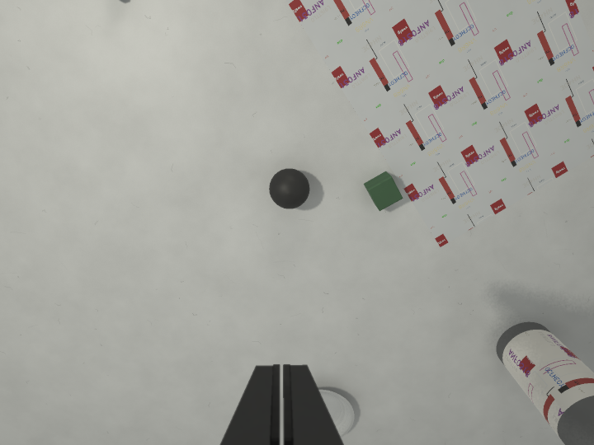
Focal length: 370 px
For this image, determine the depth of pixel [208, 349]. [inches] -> 17.9 inches
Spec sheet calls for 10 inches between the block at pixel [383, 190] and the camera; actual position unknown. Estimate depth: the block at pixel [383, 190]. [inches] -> 14.3 inches
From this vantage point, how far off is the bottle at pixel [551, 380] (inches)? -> 14.6 inches
